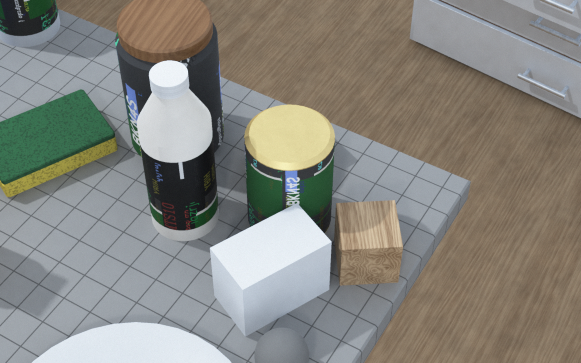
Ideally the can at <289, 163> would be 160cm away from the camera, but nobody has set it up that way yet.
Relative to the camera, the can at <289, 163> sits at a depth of 80cm.
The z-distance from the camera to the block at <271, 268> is 79cm.
